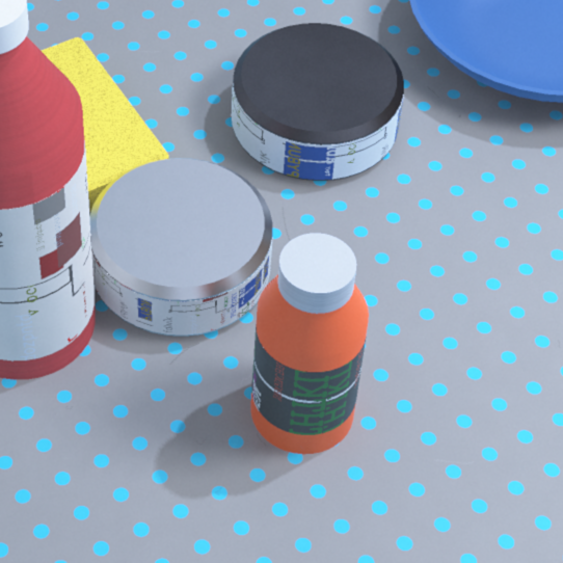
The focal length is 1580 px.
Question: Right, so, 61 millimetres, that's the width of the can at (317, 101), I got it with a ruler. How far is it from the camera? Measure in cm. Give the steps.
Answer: Actual size = 6.1 cm (from the question)
Endpoints: (232, 101), (402, 101)
Size in pixels = 402 - 232 = 170 px
Distance from the camera = focal length · actual size / size in pixels = 1580 · 6.1 / 170 = 56.7 cm
